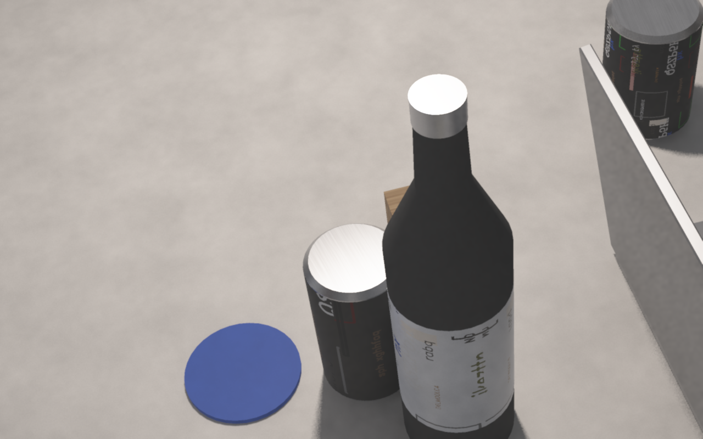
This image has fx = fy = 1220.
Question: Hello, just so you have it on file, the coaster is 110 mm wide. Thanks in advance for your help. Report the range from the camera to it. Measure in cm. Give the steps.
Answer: Actual size ≈ 11.0 cm (given)
Endpoints: (188, 393), (298, 352)
Apparent size = √((298 - 188)² + (393 - 352)²) = 117 px
Depth = focal length × actual size / apparent size = 1220 × 11.0 / 117 = 114.7 cm
